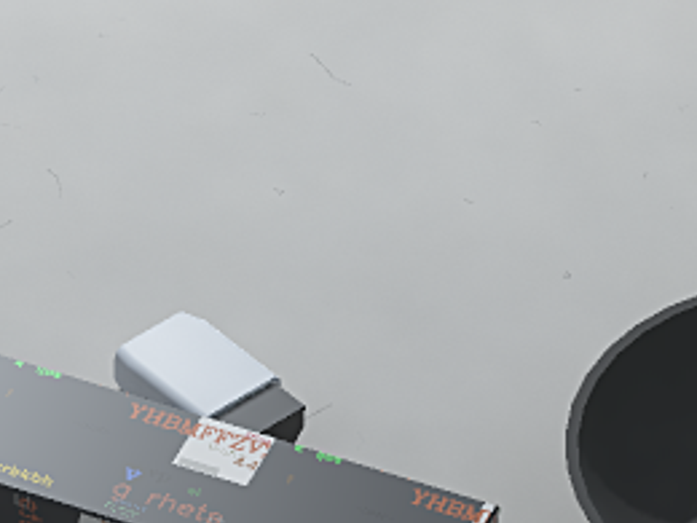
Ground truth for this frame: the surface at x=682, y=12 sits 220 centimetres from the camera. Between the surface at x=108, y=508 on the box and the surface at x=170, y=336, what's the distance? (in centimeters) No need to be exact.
11
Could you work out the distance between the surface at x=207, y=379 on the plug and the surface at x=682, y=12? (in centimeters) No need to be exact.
25
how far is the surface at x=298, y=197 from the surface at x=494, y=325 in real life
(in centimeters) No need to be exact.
8
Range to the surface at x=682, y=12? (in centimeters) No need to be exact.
220
